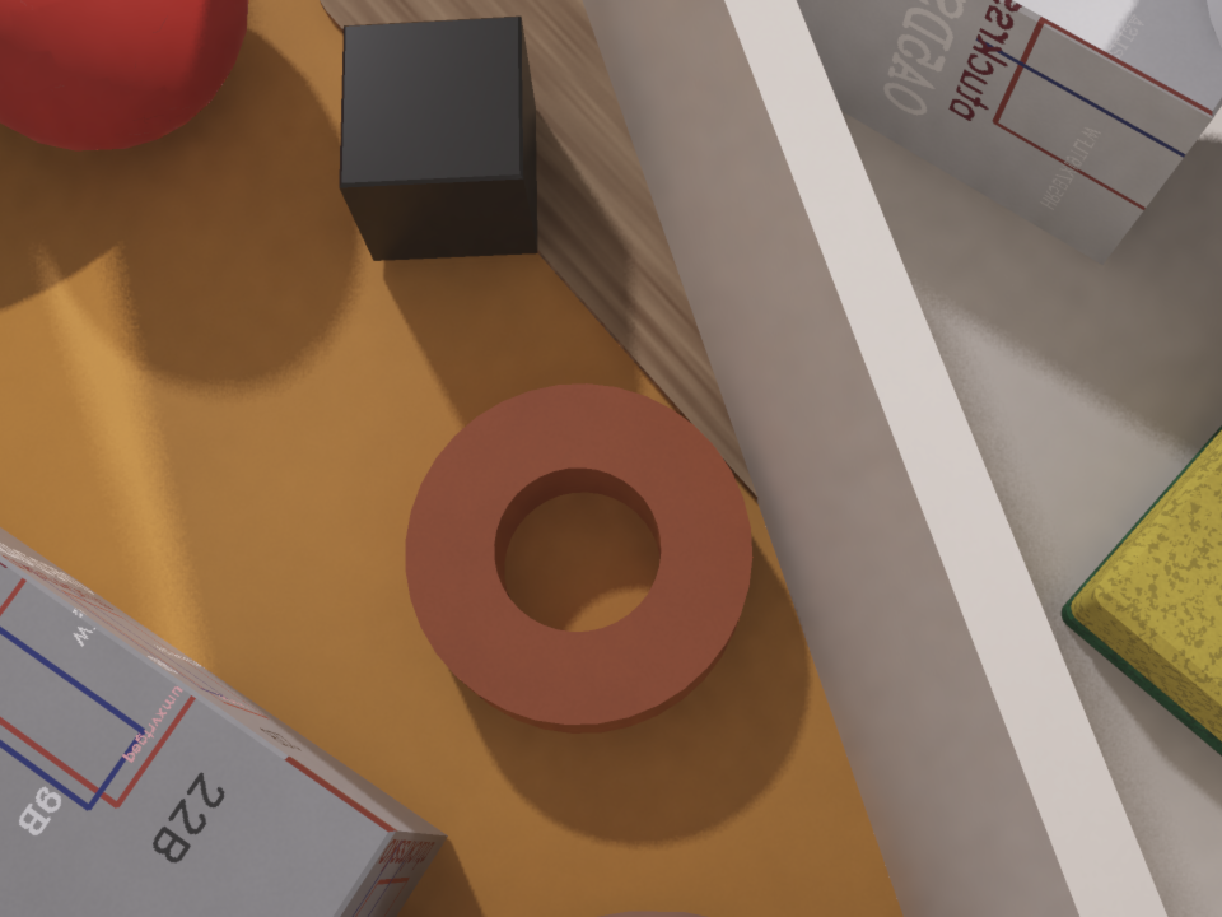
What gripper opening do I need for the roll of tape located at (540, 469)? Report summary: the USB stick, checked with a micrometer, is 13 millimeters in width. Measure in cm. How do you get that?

Distance from the camera ≈ 26.6 cm
Edge pixels: (457, 433), (704, 680)
Size in the image = √((704 − 457)² + (680 − 433)²) = 349 px
Focal length ≈ 1390 px
Actual size = distance from the camera × size in the image ÷ focal length = 26.6 × 349 ÷ 1390 = 6.7 cm
